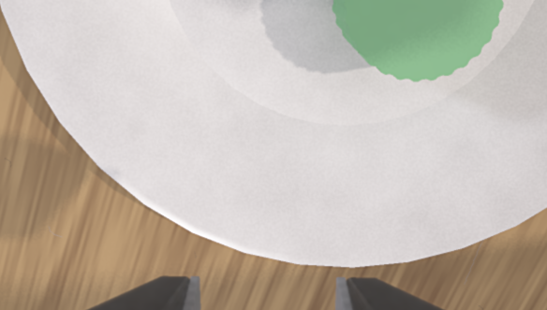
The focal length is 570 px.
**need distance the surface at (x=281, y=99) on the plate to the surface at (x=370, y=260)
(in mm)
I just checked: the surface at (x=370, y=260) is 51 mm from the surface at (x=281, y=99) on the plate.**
51

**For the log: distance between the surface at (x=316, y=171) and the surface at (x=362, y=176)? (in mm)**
13

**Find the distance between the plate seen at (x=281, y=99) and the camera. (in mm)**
157

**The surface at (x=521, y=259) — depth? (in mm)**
180

